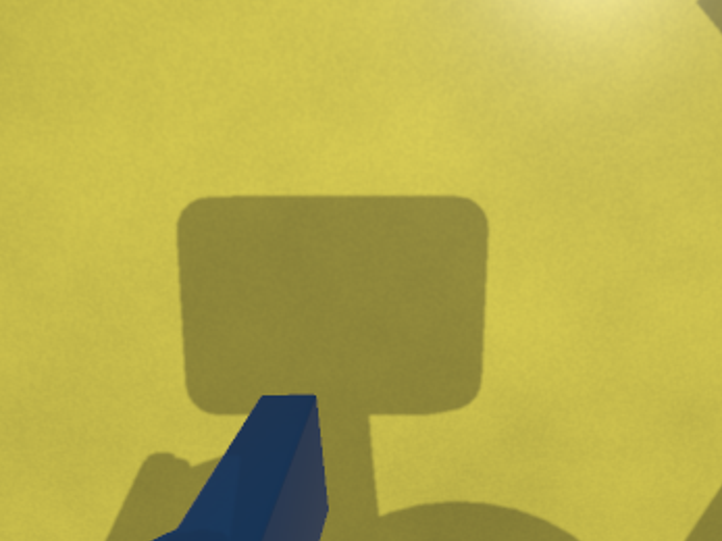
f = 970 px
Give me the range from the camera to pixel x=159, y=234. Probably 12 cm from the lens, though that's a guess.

approx. 15.9 cm

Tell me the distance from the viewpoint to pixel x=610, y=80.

approx. 14 cm

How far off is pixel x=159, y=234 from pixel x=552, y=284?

approx. 6.2 cm

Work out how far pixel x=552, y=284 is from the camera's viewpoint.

approx. 15.2 cm

